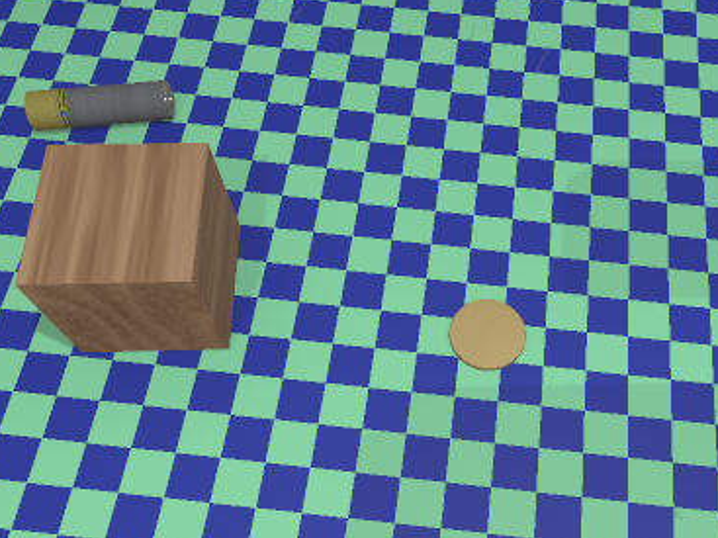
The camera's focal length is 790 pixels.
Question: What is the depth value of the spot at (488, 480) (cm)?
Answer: The camera is 23.6 cm from the spot at (488, 480).

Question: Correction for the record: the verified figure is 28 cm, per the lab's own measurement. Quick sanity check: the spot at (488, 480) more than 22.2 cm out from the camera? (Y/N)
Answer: Y

